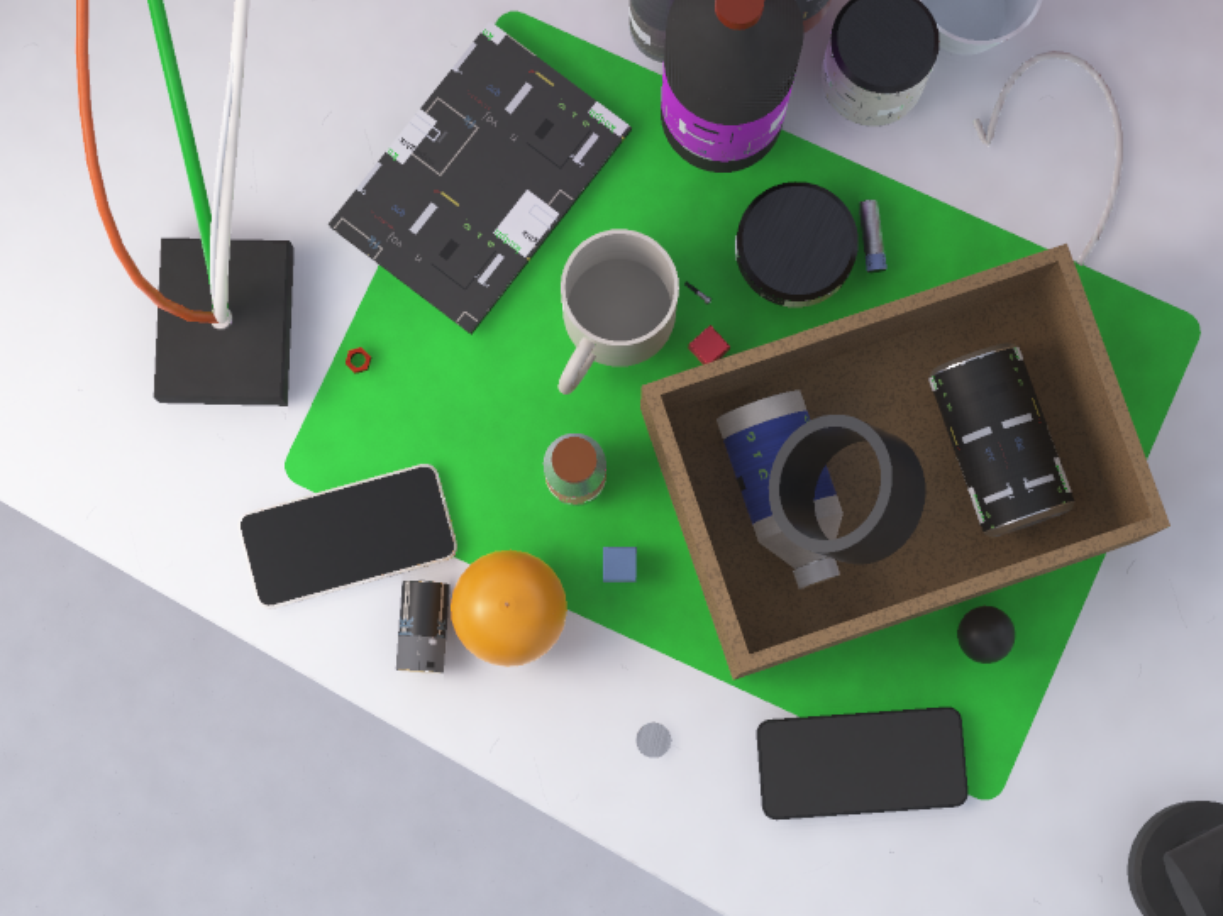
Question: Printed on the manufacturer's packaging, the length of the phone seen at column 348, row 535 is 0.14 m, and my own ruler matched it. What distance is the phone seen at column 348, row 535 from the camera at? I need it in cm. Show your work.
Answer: Actual size ~ 14.0 cm (given)
Edges: (248, 563), (445, 509)
Size in the image = sqrt((445 - 248)**2 + (563 - 509)**2) = 204 px
Focal length ~ 3040 px
Distance from the camera = focal length * actual size / size in the image = 3040 * 14.0 / 204 = 208.6 cm
